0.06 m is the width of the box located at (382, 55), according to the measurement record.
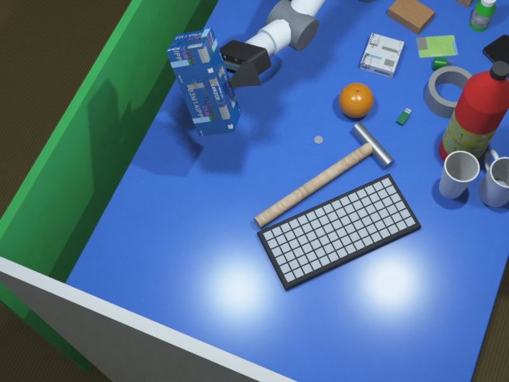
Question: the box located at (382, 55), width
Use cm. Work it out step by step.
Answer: Physical size ≈ 6.0 cm, as given
There's nothing to calculate: the width is 6.0 cm.
